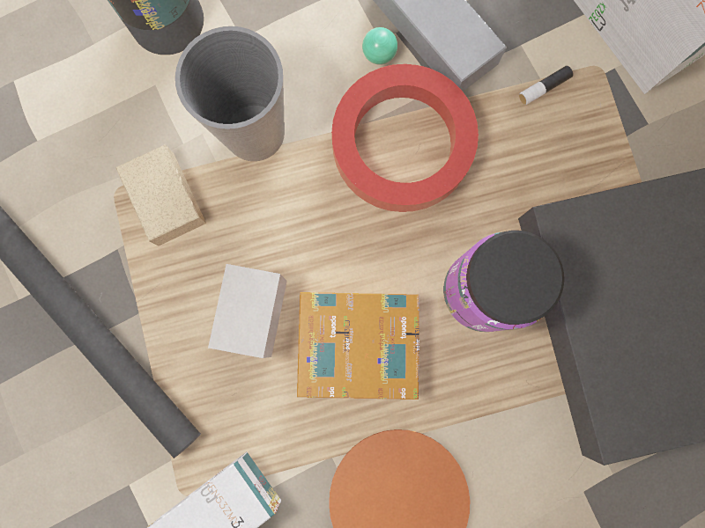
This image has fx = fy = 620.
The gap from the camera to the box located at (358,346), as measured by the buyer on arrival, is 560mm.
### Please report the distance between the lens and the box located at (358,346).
560mm

